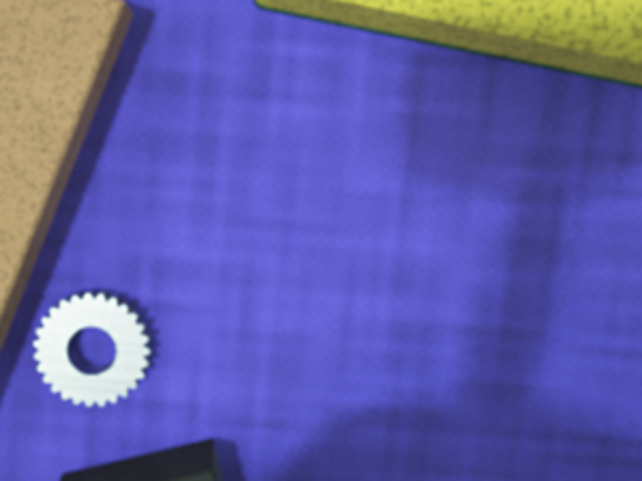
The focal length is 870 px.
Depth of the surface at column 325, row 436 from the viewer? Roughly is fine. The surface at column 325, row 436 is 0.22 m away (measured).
Based on your figure, 0.22 m.

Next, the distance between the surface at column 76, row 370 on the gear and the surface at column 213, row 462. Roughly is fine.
Straight line: 0.04 m.

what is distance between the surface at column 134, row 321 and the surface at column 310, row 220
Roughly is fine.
0.05 m

